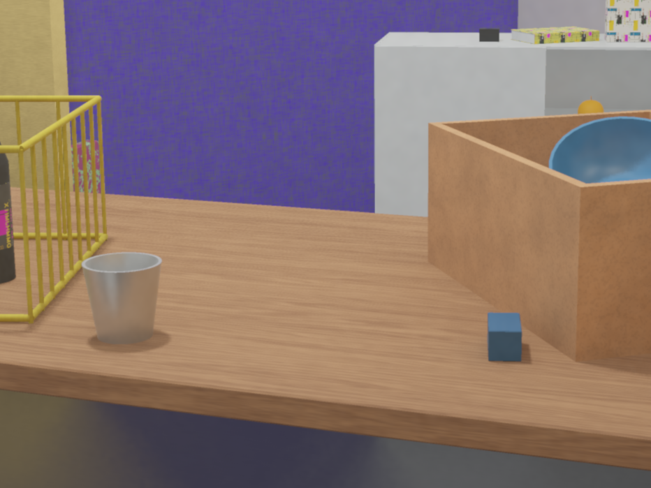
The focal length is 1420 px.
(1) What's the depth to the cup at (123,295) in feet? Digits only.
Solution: 4.6
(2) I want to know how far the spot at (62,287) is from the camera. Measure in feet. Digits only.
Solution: 5.3
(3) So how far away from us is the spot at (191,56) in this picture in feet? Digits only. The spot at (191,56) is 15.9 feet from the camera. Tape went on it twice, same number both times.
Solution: 15.9
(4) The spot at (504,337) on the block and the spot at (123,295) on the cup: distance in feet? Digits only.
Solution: 1.1
